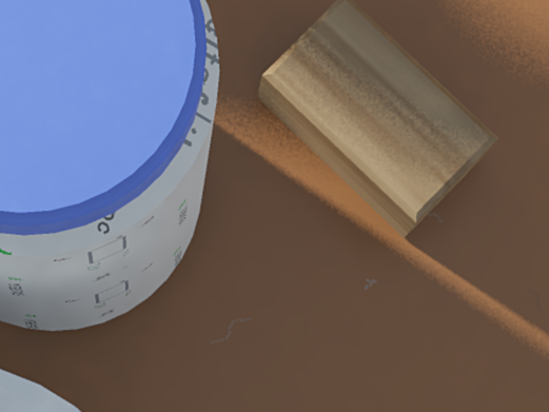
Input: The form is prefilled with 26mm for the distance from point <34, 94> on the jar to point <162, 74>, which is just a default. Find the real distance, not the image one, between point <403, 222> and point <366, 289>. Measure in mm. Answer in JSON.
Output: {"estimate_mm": 21}
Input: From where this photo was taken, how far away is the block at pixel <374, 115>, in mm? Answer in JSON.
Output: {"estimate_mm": 528}
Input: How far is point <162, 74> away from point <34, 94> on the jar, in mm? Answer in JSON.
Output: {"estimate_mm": 22}
